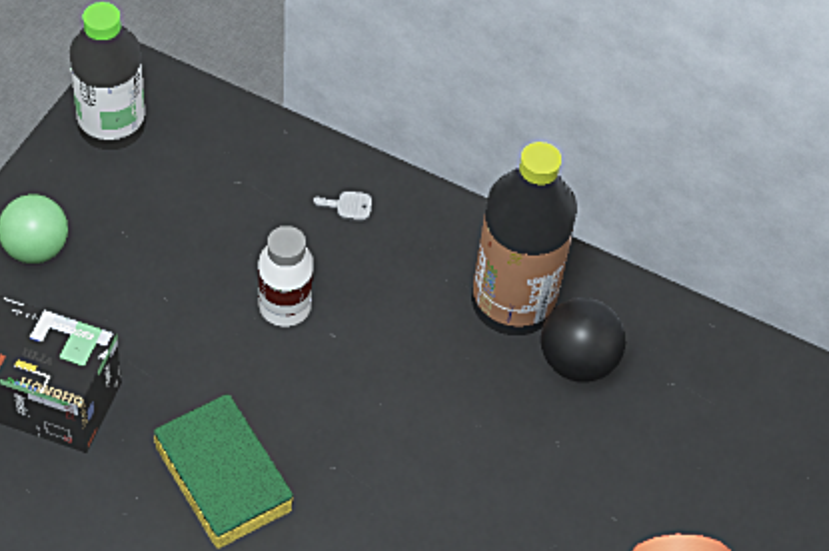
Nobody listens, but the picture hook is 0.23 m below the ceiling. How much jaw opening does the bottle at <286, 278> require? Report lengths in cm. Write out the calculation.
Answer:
Distance ≈ 150.5 cm
Endpoints: (260, 275), (310, 275)
Size in the image = 310 - 260 = 50 px
Focal length ≈ 1910 px
True size = distance × size in the image / focal length = 150.5 × 50 / 1910 = 3.9 cm
